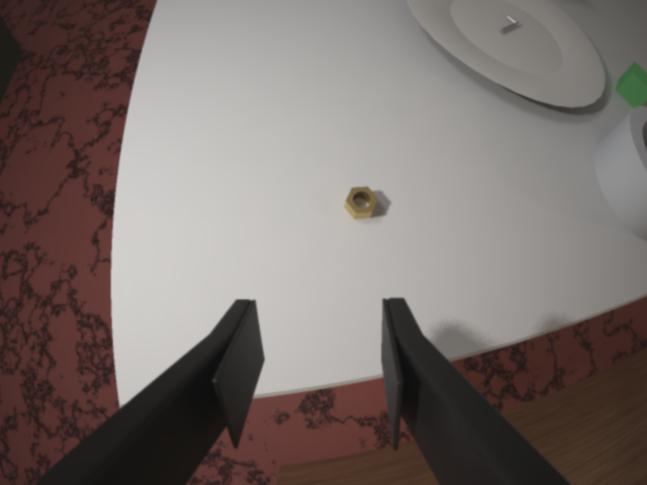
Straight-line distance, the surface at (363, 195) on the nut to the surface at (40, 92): 176.8 centimeters.
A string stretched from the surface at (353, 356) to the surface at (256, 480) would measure 87.7 centimeters.
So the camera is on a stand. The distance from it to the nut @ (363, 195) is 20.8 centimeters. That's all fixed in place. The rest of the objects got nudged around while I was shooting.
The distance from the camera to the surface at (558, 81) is 25.4 centimeters.
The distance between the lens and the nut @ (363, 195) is 20.8 centimeters.
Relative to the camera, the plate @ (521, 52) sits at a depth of 26.9 centimeters.
